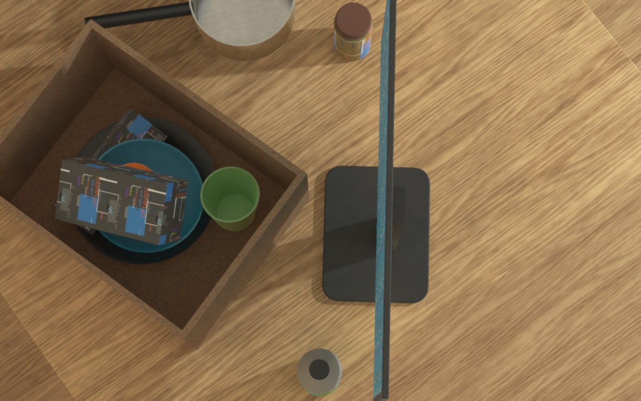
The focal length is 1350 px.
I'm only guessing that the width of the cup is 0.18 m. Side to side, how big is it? 0.1 m
